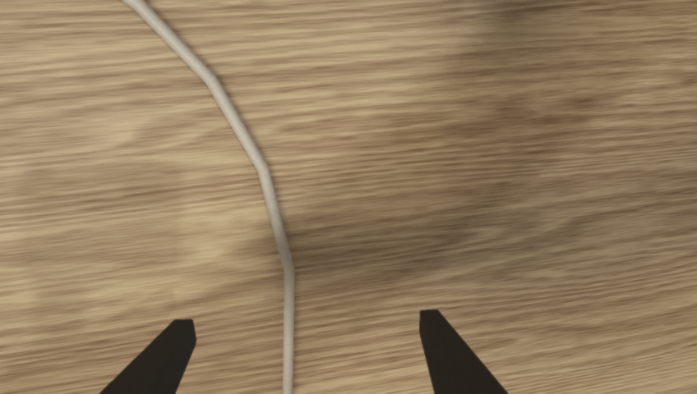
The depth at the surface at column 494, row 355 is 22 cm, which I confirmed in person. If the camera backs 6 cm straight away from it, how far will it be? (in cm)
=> 28 cm
